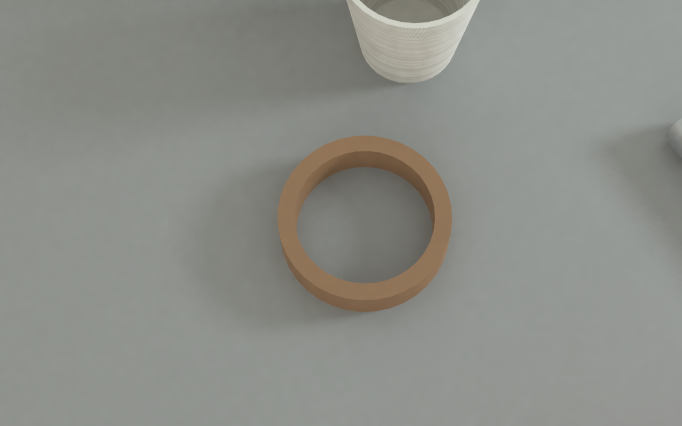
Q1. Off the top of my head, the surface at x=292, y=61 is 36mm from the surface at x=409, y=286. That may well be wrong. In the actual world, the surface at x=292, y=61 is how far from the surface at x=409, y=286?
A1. Approx. 160mm.

